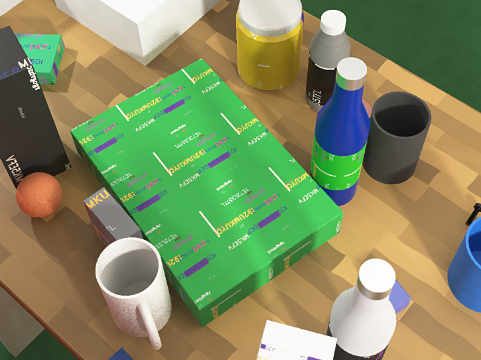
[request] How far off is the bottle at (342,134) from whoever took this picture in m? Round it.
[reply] Roughly 0.79 metres.
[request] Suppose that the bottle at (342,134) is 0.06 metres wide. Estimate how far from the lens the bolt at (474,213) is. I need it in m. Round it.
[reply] Roughly 0.93 metres.
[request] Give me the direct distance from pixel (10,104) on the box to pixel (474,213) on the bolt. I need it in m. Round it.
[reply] Roughly 0.58 metres.
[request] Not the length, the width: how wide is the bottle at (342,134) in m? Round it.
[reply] 0.06 metres.
